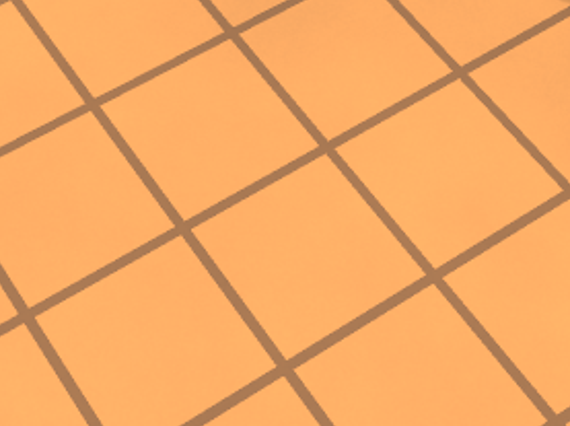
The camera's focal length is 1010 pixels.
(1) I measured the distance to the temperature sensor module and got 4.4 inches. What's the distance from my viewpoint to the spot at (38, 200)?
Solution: About 8 inches.
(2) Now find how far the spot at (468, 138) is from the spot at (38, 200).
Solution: About 3.6 inches.
